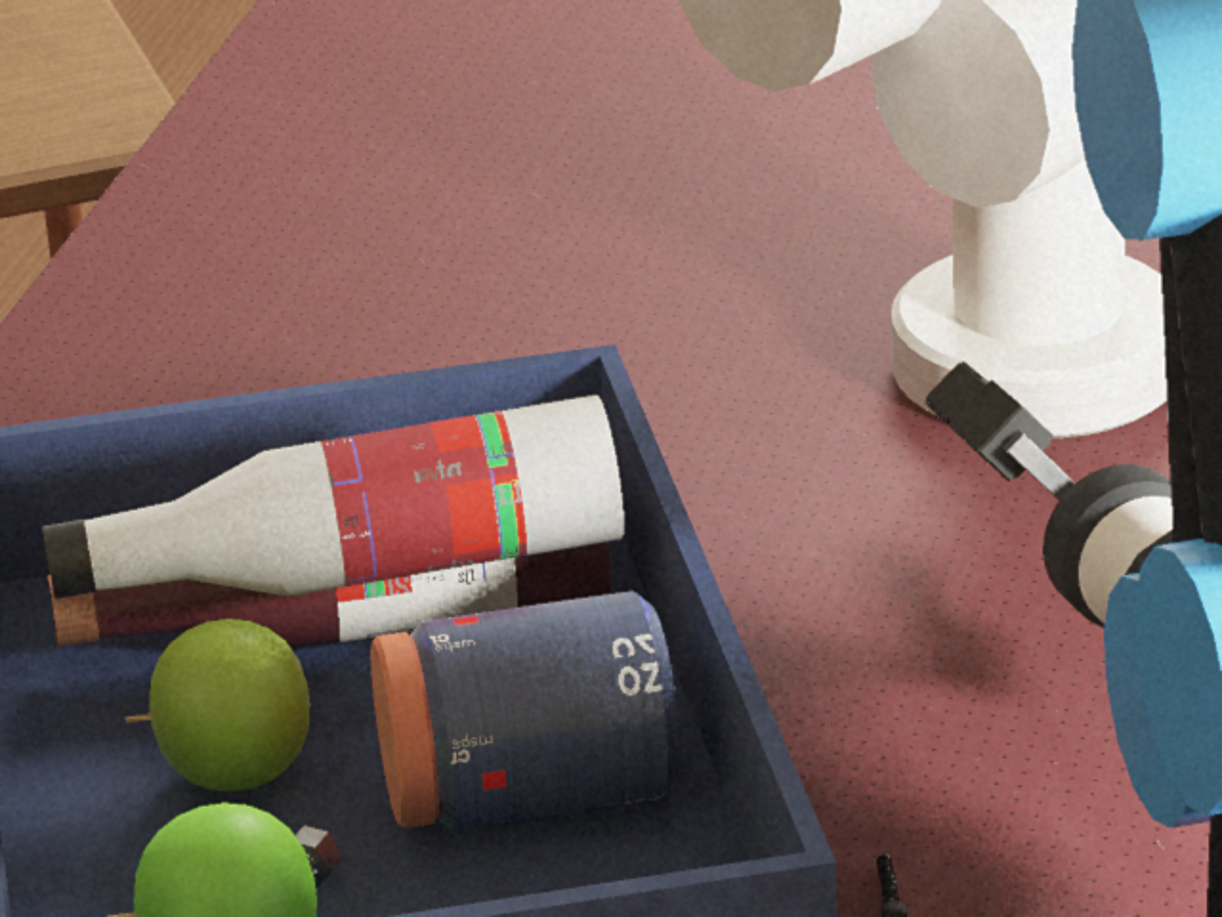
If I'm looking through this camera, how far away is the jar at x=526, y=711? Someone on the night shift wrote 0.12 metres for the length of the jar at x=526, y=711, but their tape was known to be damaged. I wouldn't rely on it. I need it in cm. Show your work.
Actual span: about 11.8 cm
Edges: (378, 734), (675, 691)
Apparent span = sqrt((675 - 378)^2 + (734 - 691)^2) = 300 px
Focal length: about 4060 px
Distance from the camera = focal length * actual span / apparent span = 4060 * 11.8 / 300 = 159.7 cm
